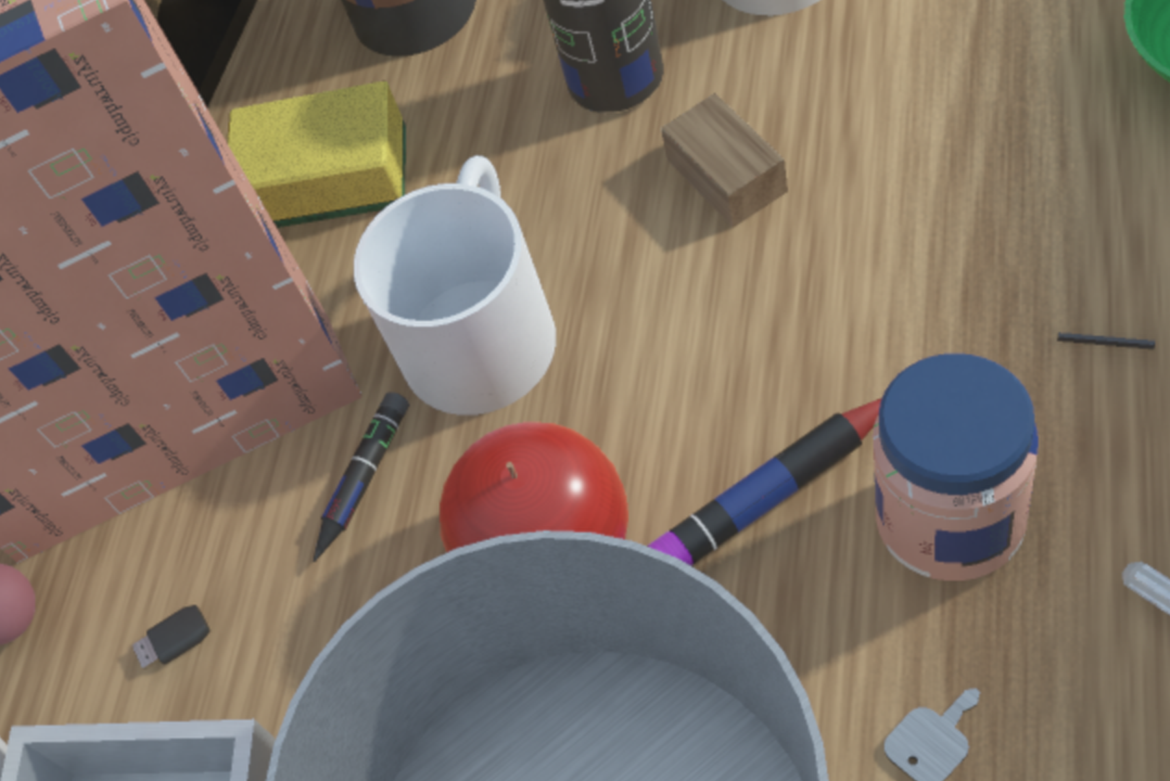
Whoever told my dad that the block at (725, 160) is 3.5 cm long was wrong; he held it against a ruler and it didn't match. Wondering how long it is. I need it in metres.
about 0.063 m
